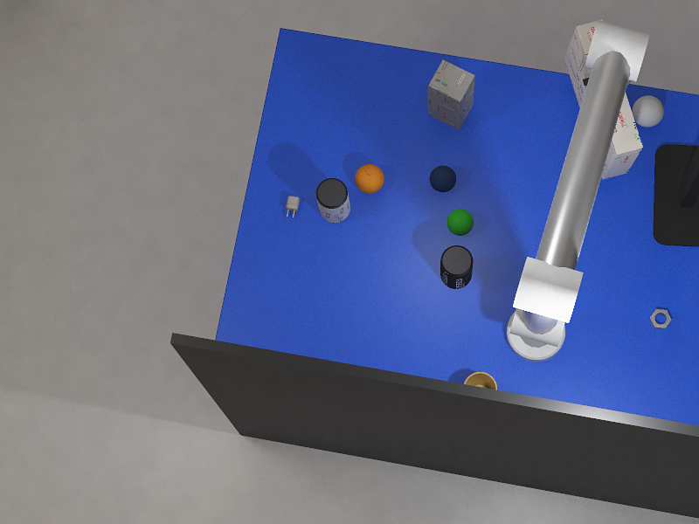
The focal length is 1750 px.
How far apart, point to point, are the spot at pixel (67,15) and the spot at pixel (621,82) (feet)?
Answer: 6.5
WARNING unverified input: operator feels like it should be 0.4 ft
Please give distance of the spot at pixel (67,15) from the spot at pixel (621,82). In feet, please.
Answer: 6.5
